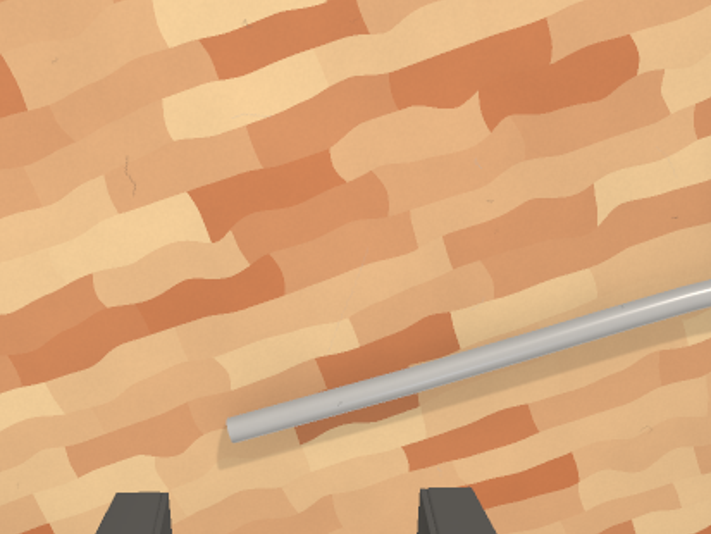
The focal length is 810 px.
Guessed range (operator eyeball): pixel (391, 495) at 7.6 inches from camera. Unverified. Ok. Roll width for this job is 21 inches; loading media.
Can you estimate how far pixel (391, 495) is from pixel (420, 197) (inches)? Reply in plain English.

Just about 3.3 inches.

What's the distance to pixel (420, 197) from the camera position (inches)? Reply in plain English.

7.4 inches, roughly.

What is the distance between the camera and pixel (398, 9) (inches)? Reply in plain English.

6.7 inches or so.

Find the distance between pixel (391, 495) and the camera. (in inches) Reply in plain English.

8.7 inches.

